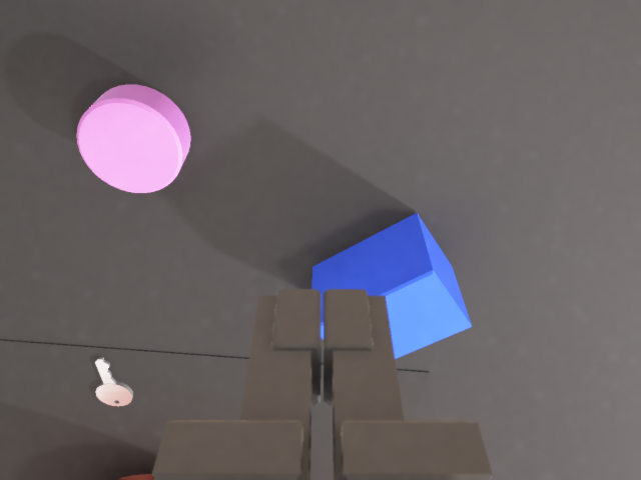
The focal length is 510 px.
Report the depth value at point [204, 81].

9.2 in

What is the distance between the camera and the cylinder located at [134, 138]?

9 in

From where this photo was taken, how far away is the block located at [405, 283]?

9.5 in

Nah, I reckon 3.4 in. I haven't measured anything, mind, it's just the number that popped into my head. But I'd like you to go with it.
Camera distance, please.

9.5 in

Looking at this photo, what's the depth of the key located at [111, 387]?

14.1 in

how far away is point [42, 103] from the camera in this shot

9.5 in

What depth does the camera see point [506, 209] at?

10.9 in

